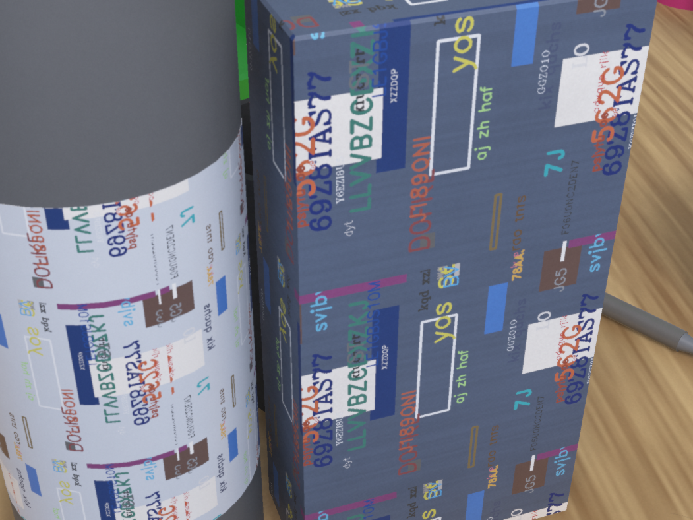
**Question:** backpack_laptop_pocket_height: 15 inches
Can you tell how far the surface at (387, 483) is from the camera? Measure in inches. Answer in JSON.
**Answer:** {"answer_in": 12.4}

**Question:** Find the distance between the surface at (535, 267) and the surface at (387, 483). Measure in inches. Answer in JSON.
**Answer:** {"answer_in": 3.1}

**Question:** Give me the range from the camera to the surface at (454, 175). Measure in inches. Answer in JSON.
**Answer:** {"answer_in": 10.3}

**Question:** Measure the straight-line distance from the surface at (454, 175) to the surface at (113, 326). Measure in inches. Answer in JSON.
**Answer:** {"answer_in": 3.5}

